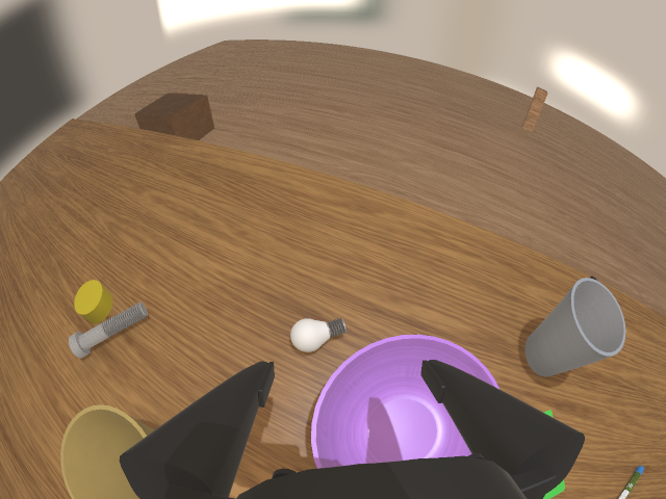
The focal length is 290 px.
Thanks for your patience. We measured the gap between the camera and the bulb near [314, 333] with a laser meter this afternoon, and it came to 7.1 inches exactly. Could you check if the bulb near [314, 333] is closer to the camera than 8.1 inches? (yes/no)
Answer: Yes
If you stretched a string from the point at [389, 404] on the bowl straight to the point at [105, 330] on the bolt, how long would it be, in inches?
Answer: 8.6 inches
